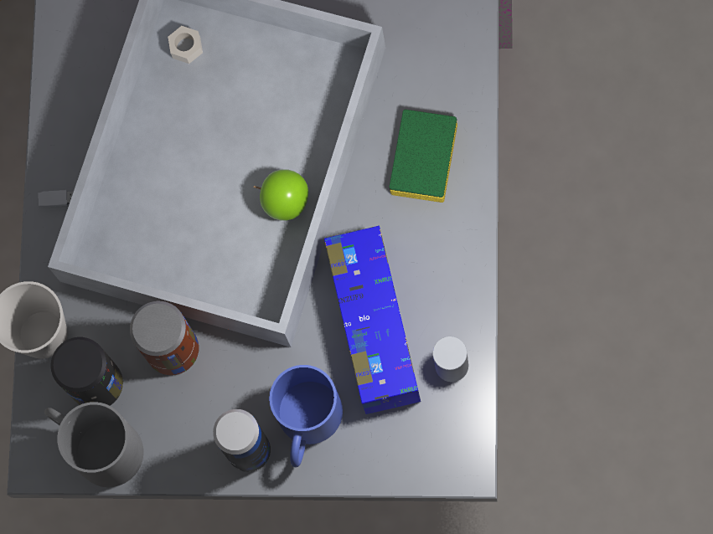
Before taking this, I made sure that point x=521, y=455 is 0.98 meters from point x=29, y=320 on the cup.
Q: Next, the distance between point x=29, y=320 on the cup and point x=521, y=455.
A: 0.98 meters.
